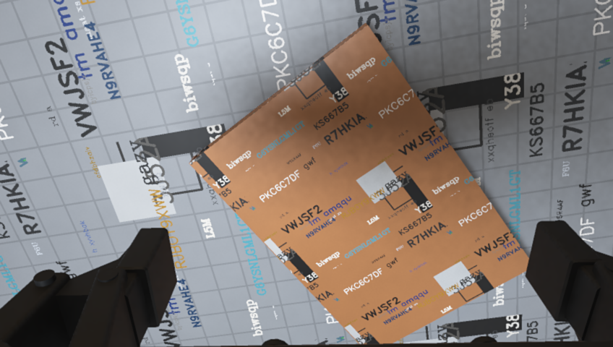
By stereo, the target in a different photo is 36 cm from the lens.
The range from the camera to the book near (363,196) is 25.3 cm.
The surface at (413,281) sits 27.6 cm from the camera.
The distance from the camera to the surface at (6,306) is 9.9 cm.
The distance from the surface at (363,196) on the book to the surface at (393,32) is 8.8 cm.
